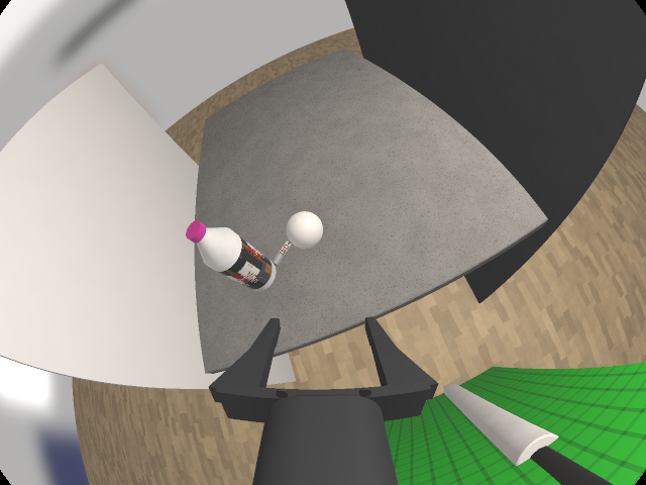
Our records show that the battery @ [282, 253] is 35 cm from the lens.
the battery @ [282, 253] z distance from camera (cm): 35
